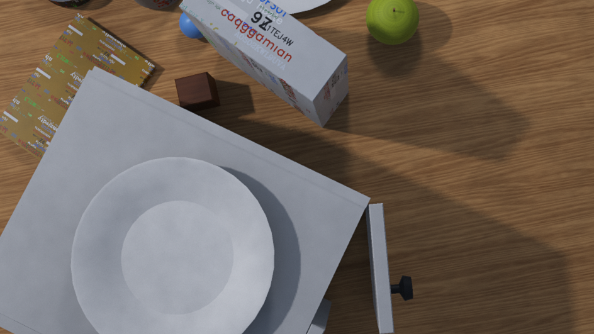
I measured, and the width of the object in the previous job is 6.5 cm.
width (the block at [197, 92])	4.8 cm.
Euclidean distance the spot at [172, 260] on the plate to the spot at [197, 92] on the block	25.6 cm.
